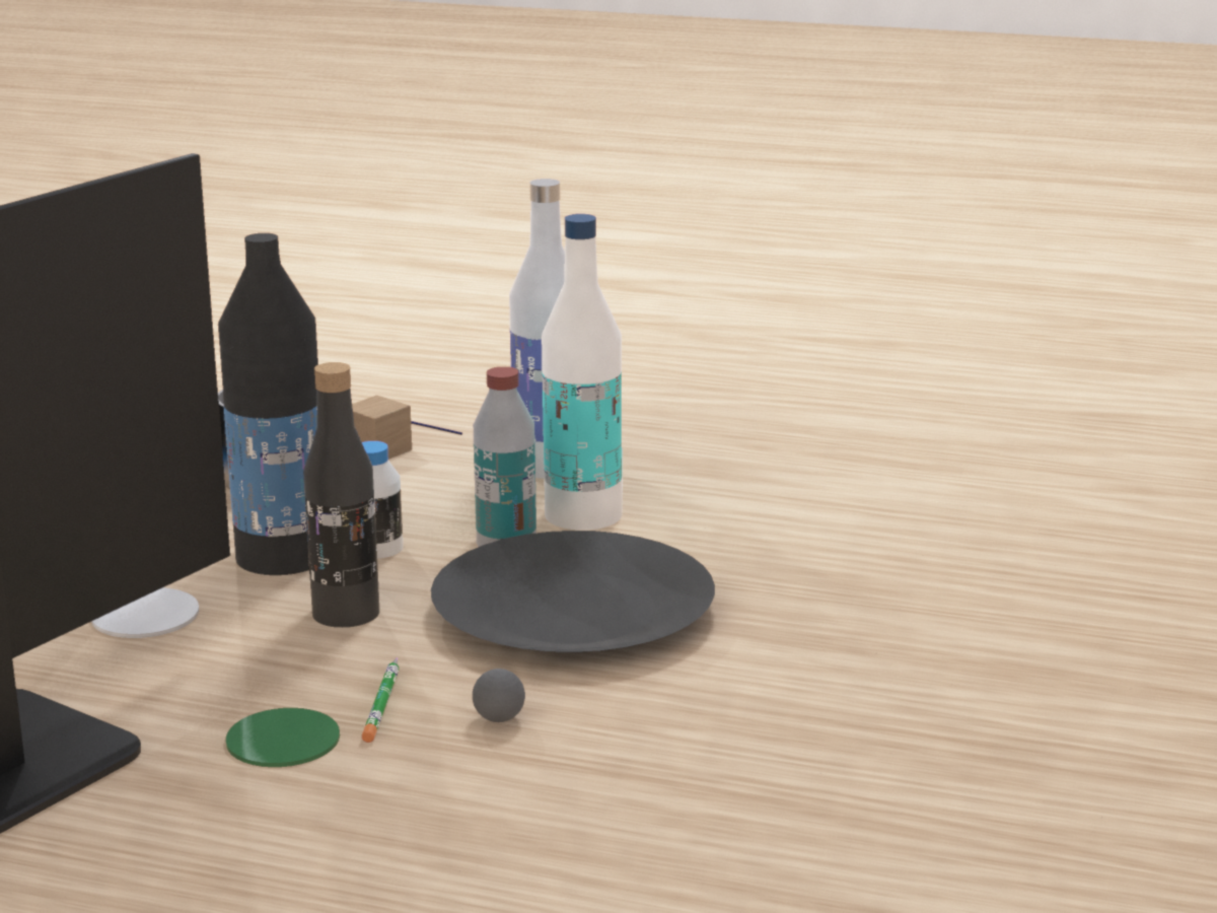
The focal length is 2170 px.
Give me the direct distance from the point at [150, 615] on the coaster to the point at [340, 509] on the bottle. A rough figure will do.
0.2 metres
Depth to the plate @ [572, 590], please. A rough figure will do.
2 metres
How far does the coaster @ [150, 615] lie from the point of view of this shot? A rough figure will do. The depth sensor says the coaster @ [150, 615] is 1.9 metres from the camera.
1.9 metres
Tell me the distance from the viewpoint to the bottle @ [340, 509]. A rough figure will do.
1.8 metres
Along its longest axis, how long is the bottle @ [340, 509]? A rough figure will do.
0.2 metres
